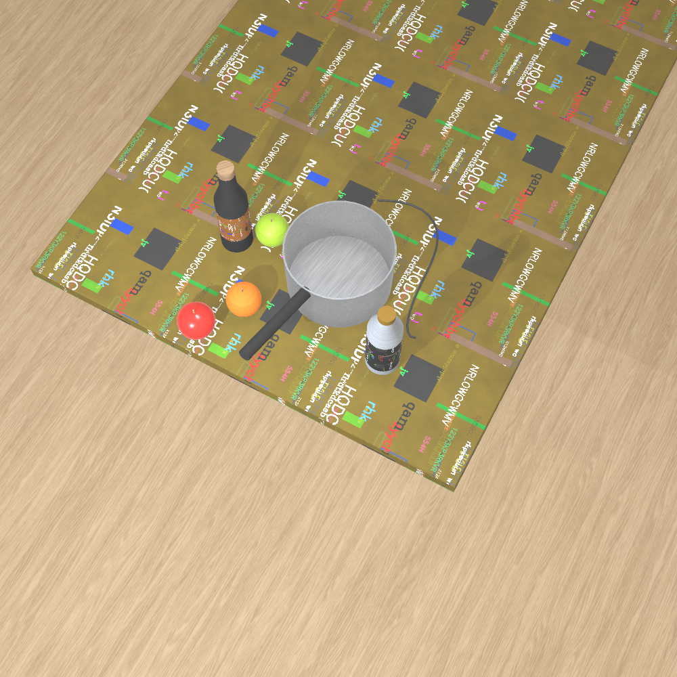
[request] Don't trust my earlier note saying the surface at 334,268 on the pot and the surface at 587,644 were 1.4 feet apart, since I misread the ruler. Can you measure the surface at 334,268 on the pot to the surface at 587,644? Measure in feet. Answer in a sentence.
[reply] I'd say 3.9 feet.
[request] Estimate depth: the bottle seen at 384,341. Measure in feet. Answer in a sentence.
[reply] It's about 5.5 feet away.
